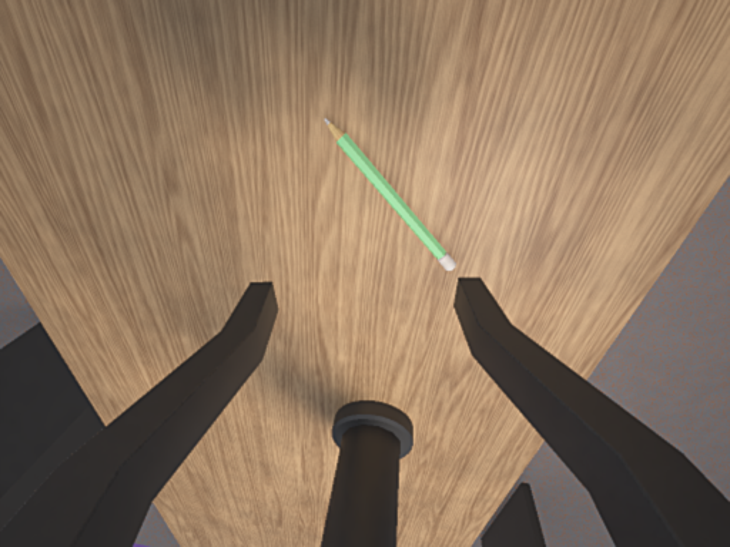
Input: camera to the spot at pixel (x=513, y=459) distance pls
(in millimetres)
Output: 369
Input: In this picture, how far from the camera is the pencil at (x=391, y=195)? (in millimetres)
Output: 215
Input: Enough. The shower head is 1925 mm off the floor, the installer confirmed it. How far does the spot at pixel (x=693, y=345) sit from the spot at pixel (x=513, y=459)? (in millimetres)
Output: 1362
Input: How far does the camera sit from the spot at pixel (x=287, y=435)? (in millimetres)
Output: 406
